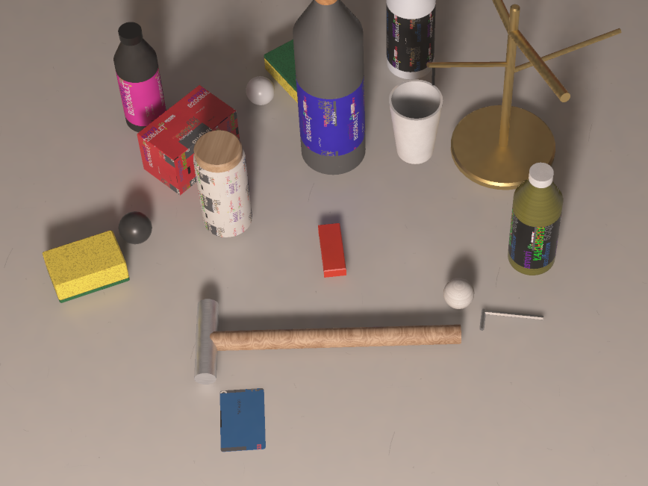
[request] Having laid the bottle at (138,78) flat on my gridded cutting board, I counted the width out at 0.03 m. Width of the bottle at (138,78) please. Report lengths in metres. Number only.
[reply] 0.03
